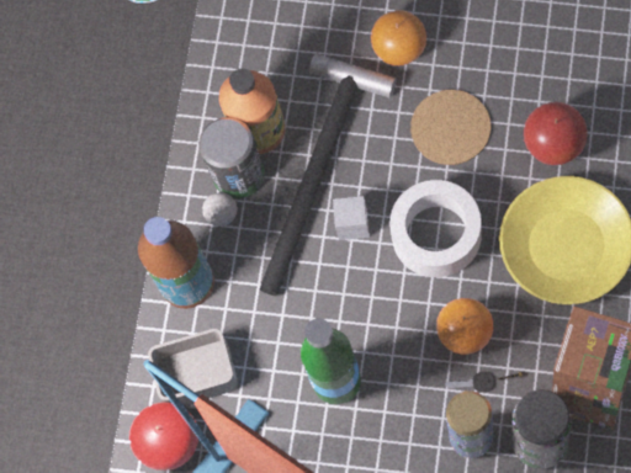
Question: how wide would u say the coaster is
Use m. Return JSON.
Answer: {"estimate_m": 0.1}

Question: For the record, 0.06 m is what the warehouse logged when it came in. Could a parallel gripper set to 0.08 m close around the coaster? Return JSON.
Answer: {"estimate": true}

